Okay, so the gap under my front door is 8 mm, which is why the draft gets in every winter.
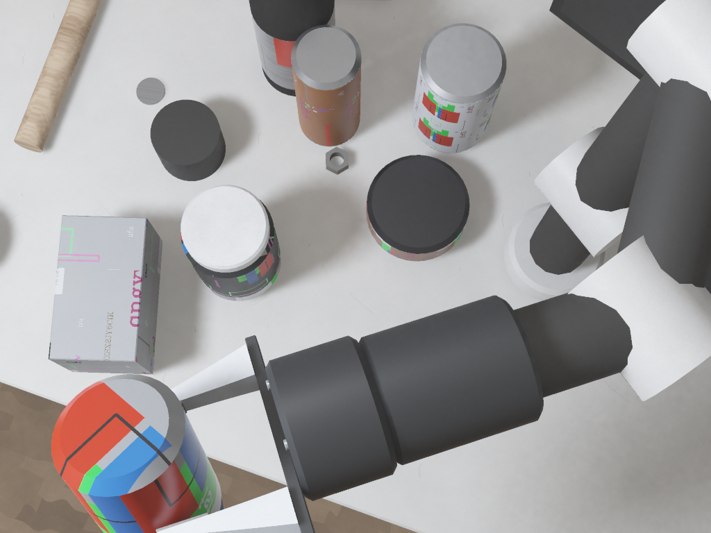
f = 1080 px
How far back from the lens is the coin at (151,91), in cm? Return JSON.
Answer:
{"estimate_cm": 94.4}
